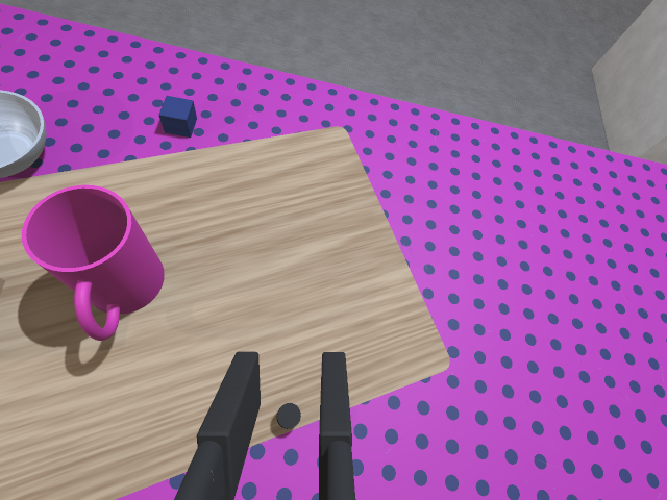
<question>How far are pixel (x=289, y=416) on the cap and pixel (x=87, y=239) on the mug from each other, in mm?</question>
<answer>approximately 244 mm</answer>
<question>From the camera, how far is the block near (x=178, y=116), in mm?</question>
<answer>approximately 444 mm</answer>
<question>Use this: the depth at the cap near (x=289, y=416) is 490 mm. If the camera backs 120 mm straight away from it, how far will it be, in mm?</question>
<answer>610 mm</answer>
